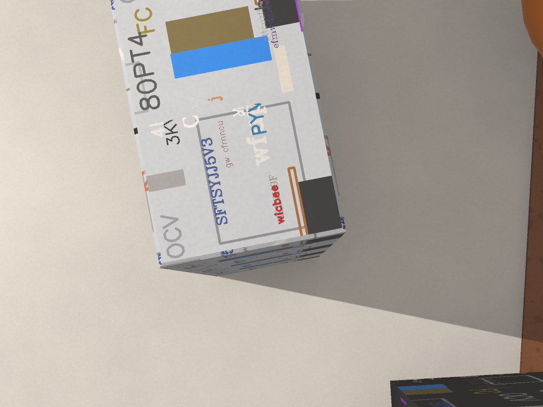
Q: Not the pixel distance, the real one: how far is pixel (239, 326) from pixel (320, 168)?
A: 7 inches
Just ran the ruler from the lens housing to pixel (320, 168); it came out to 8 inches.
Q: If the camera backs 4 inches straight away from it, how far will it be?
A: 12 inches
